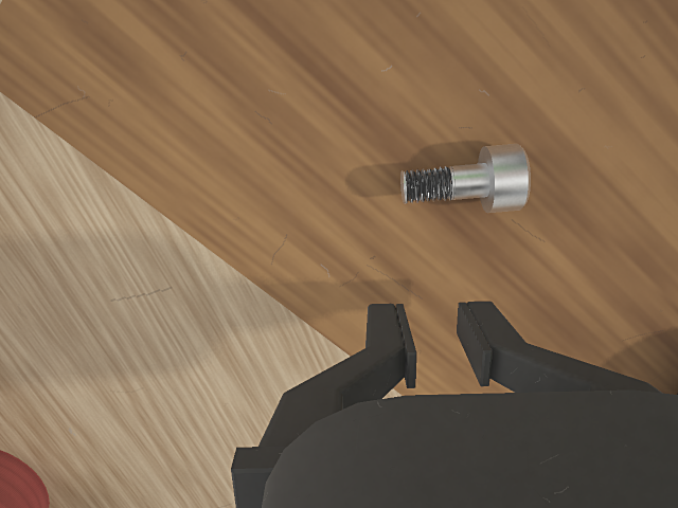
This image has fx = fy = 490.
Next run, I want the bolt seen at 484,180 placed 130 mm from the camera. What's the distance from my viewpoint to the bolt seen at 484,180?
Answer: 137 mm
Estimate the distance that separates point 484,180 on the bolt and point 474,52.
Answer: 36 mm
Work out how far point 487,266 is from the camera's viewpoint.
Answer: 162 mm
